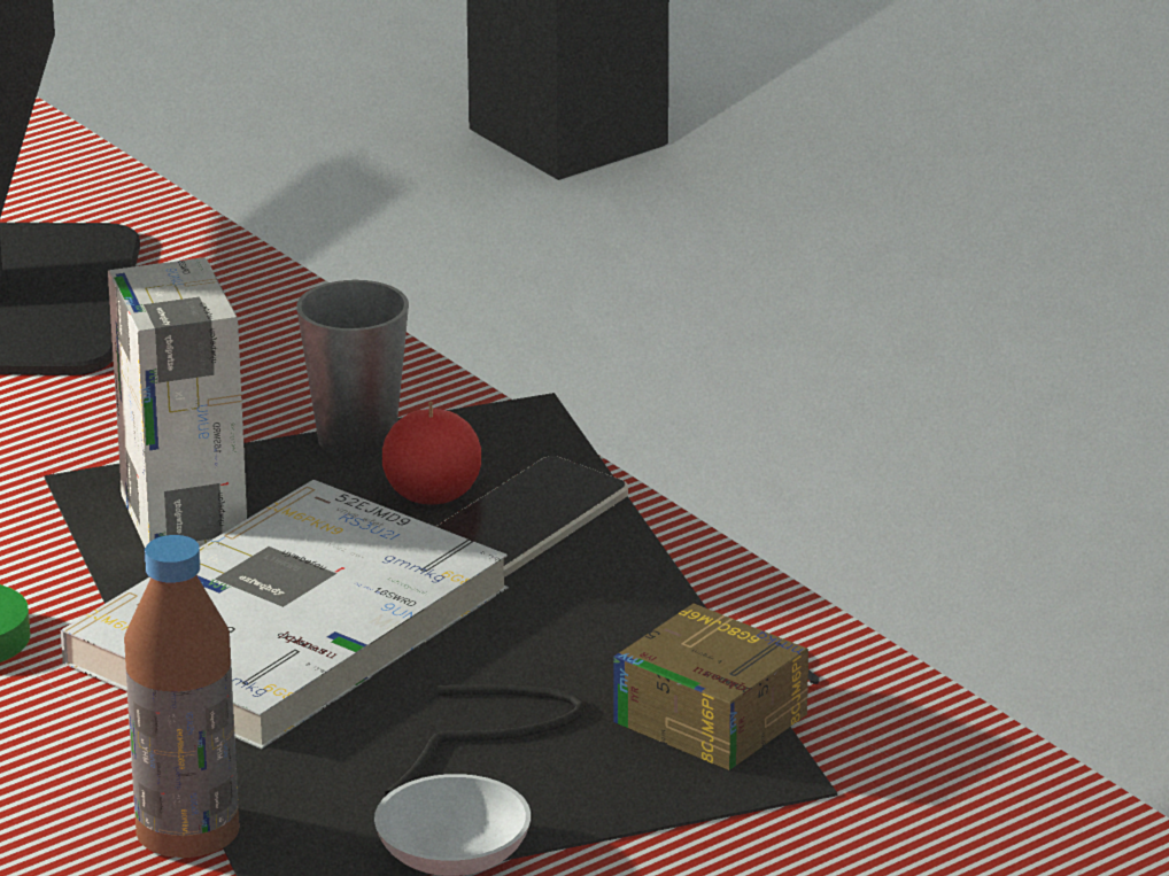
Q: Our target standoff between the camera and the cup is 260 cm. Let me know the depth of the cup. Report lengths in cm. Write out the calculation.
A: Actual span ≈ 11.6 cm
Endpoints: (352, 280), (352, 456)
Span in pixels = 456 - 280 = 176 px
Focal length ≈ 4520 px
Depth = focal length * actual span / span in pixels = 4520 * 11.6 / 176 = 297.9 cm
